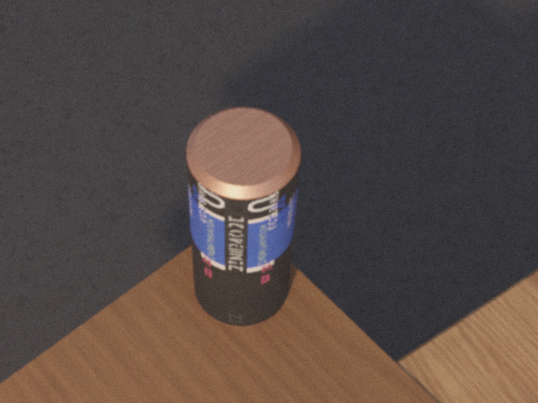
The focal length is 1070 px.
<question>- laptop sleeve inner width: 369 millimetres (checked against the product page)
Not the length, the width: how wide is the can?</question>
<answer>51 millimetres</answer>
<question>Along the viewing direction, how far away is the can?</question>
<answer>489 millimetres</answer>
